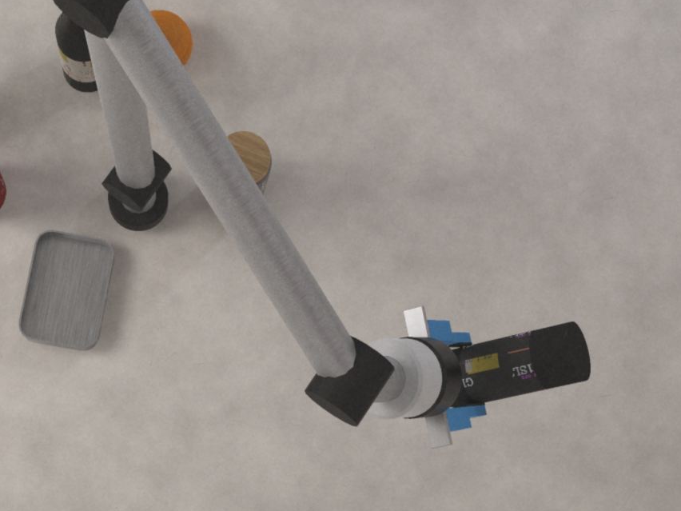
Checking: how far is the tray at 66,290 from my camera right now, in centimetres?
174
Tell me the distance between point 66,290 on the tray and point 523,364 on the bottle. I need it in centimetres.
58
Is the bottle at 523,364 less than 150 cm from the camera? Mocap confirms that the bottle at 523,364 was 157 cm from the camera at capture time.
no
